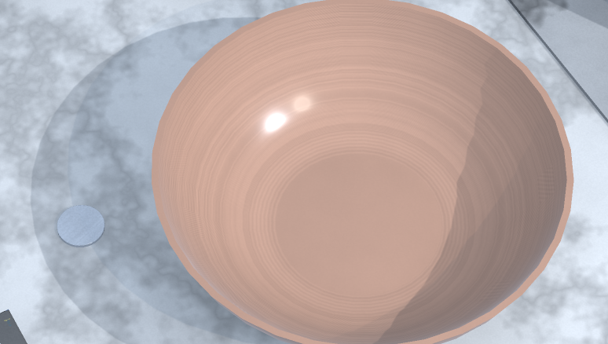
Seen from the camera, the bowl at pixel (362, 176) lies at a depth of 39 in.
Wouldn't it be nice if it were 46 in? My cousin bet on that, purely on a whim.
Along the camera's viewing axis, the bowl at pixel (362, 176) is 39 in out.
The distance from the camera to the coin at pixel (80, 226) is 39 in.
